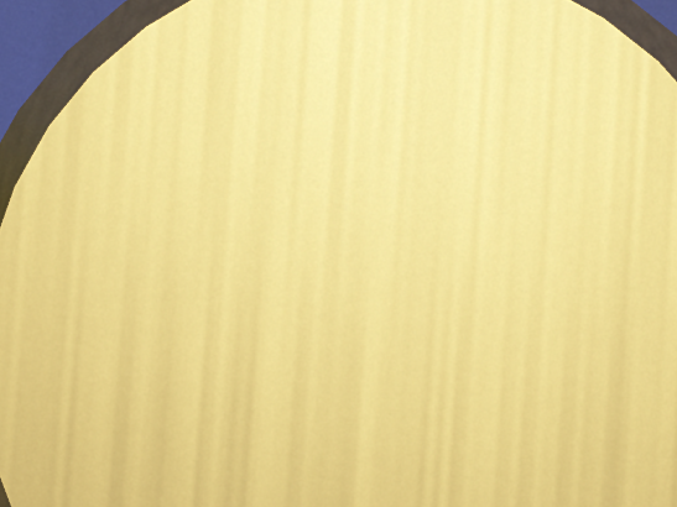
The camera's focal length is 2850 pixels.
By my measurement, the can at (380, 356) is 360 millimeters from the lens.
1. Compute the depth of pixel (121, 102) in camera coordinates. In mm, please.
363 millimeters
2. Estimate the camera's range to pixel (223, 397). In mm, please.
359 millimeters
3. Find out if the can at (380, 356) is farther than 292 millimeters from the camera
yes
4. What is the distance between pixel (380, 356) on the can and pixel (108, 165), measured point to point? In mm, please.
42 millimeters
